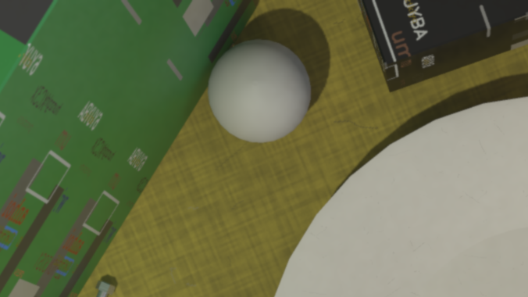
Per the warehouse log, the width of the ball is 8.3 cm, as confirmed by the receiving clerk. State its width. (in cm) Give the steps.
Real size ≈ 8.3 cm (given)
No estimate is needed, so the answer is 8.3 cm.
